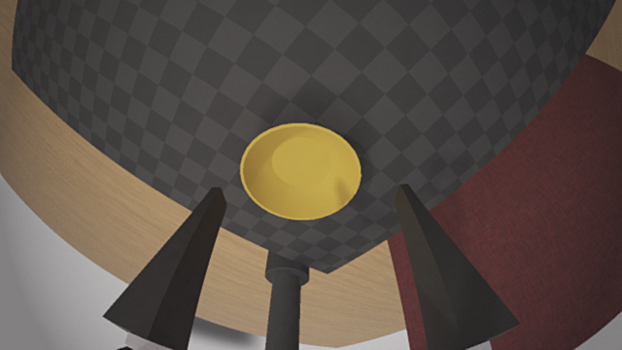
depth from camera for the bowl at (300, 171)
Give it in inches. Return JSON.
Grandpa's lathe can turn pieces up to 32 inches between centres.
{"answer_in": 10.9}

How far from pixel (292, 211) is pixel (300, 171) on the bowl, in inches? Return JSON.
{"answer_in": 2.1}

